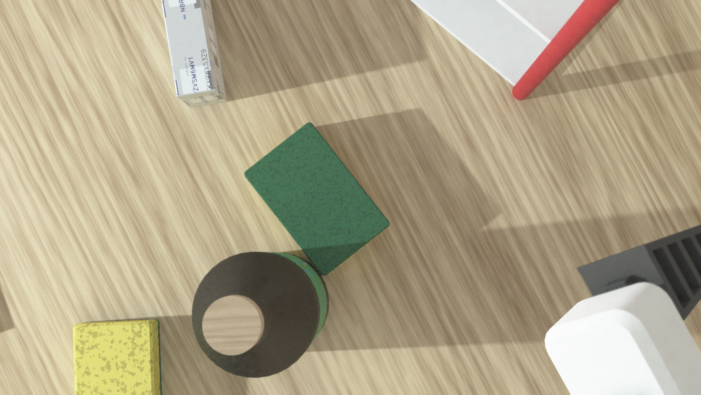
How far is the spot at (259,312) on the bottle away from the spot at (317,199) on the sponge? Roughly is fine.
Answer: 27 centimetres
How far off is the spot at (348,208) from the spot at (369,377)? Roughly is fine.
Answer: 13 centimetres
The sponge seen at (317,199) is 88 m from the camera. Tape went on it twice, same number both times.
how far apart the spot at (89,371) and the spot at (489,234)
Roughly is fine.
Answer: 31 centimetres
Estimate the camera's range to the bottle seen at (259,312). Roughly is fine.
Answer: 62 centimetres
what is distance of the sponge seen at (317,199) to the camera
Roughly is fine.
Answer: About 88 centimetres, going by the photo. Is 88 m a typo?
